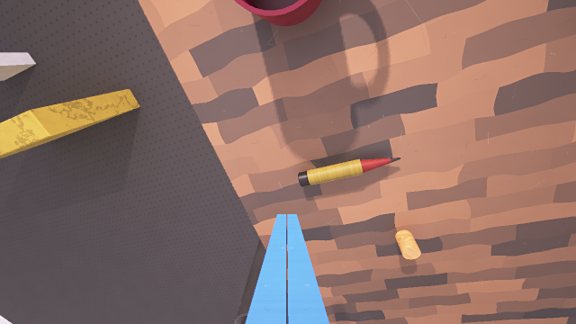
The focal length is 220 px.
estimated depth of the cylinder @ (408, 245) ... 286 mm
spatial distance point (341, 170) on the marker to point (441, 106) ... 122 mm
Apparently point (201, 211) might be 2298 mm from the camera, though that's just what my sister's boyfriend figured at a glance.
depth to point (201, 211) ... 1589 mm
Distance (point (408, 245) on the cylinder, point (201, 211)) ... 1537 mm
